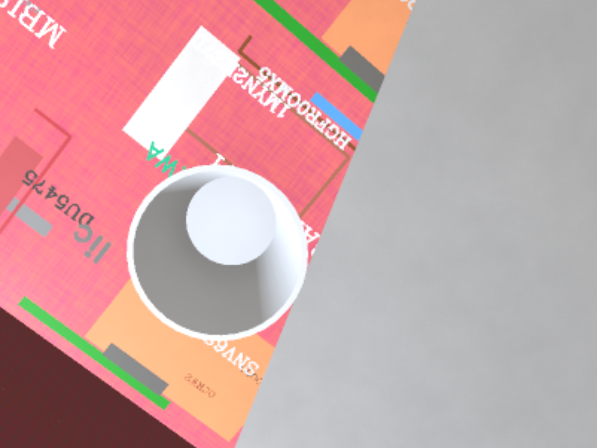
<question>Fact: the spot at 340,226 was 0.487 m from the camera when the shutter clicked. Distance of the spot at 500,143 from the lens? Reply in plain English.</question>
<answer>It's 0.48 m away.</answer>
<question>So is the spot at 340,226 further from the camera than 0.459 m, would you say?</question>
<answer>yep</answer>
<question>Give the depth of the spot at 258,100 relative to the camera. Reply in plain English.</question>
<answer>The depth is 0.471 m.</answer>
